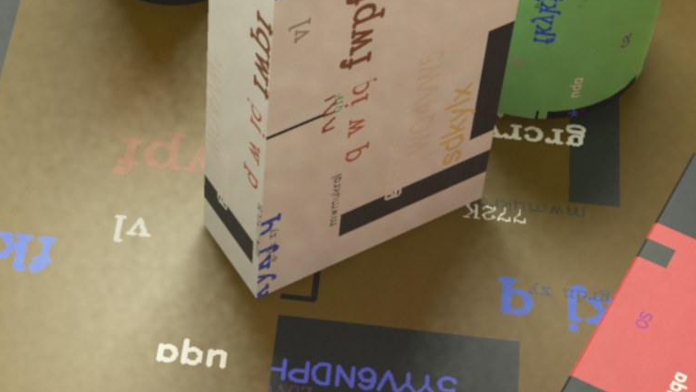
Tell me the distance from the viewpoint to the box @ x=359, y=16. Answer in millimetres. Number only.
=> 595
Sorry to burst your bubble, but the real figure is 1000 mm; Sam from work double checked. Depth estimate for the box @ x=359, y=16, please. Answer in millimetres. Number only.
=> 1000
